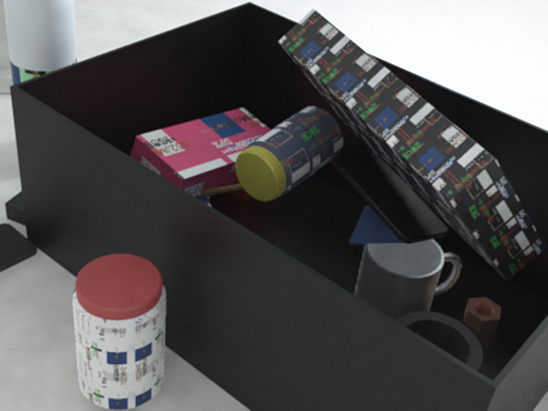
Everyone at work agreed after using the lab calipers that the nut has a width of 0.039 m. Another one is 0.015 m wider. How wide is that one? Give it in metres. 0.054 m
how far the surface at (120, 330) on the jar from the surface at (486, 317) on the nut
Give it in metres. 0.442 m
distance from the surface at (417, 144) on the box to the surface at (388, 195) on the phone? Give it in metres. 0.203 m
